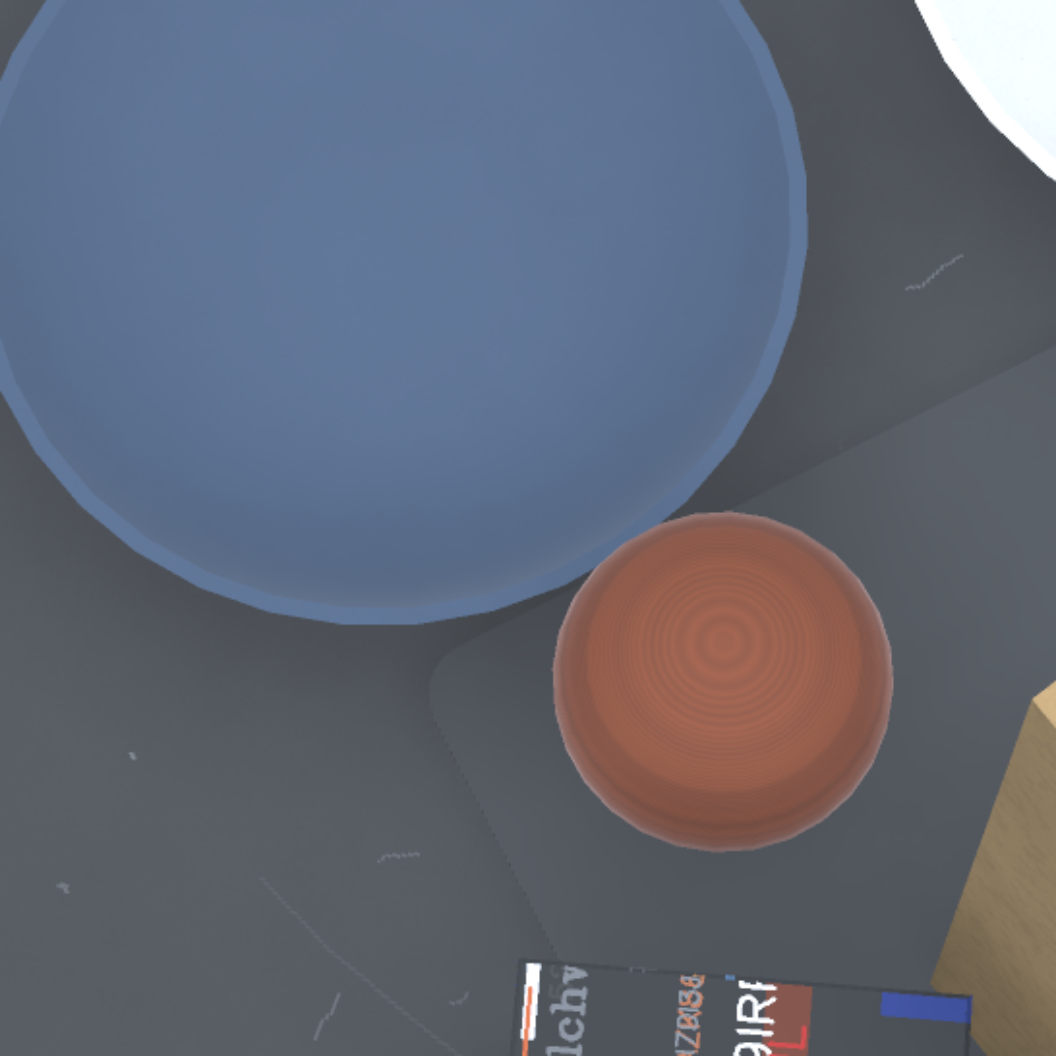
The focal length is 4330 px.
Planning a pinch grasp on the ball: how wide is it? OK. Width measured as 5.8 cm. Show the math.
Physical span ≈ 5.8 cm (from the question)
So the width is 5.8 cm.
